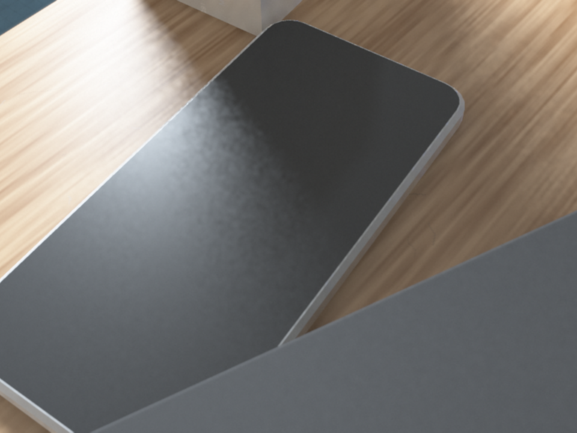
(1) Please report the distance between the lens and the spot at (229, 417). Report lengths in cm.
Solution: About 11.8 centimetres
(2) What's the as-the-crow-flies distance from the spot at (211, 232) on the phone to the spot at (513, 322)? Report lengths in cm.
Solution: About 10.9 centimetres
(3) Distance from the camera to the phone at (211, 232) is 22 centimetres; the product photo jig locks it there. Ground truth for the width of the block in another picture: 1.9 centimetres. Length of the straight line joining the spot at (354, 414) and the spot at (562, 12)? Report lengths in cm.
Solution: About 22.2 centimetres
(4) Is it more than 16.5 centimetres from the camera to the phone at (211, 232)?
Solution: Yep
